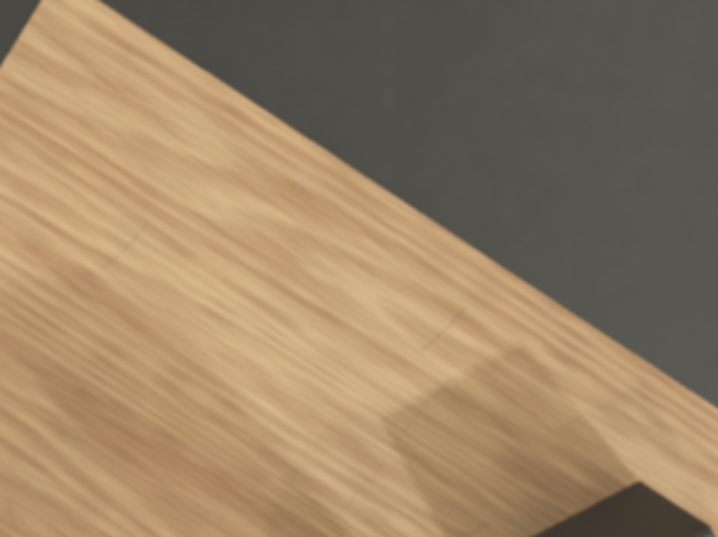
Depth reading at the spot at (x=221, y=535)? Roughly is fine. 0.25 meters
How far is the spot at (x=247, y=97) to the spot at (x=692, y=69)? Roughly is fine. 0.11 meters
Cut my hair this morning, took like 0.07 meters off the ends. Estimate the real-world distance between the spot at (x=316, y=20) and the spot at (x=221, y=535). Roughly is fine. 0.13 meters
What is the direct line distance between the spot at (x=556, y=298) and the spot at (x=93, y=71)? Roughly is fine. 0.13 meters
